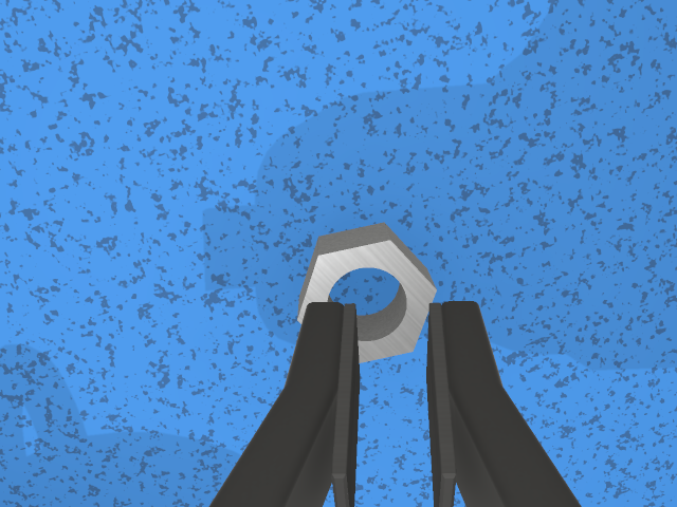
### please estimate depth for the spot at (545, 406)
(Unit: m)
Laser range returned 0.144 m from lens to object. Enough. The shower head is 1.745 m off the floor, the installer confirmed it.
0.144 m

